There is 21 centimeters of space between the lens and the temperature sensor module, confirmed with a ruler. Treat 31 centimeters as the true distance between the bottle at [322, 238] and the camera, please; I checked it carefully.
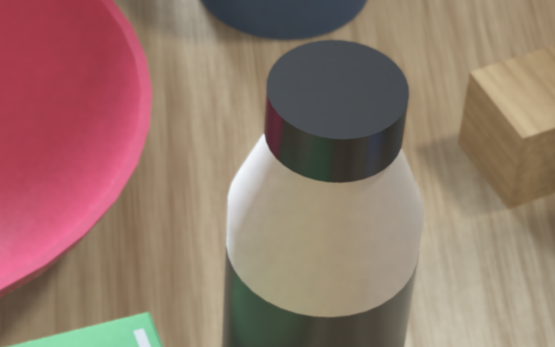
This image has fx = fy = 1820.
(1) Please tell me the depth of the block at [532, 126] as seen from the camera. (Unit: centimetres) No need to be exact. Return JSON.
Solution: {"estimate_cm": 40}
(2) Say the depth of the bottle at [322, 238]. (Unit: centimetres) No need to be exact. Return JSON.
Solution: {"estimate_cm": 31}
